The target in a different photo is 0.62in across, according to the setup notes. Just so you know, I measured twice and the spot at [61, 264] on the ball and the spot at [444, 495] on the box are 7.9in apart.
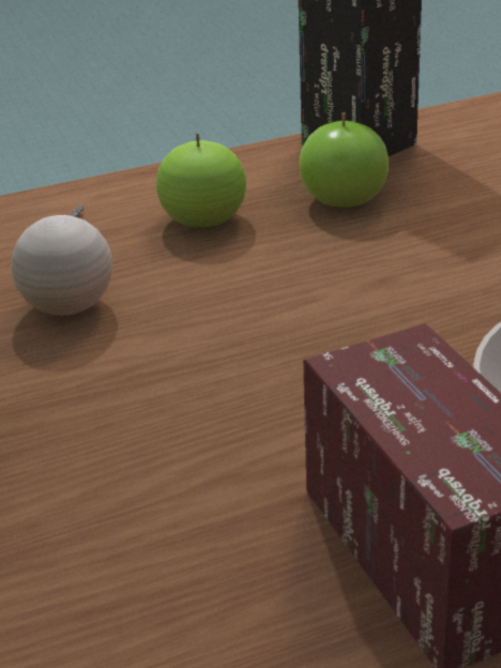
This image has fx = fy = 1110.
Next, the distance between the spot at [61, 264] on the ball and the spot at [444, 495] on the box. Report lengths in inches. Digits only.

7.9

